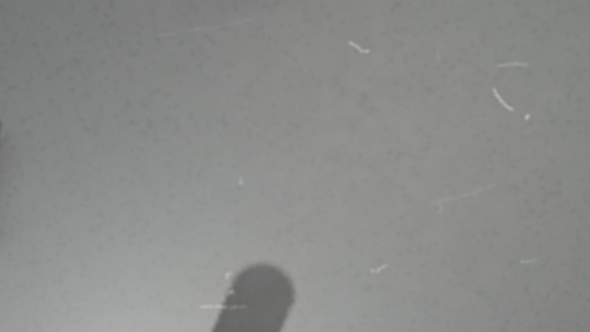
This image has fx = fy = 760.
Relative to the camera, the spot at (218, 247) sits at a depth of 341 millimetres.
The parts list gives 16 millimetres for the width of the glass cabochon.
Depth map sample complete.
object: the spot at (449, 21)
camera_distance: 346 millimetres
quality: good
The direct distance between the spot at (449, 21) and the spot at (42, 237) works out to 221 millimetres.
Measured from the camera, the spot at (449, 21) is 346 millimetres away.
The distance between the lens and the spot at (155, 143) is 362 millimetres.
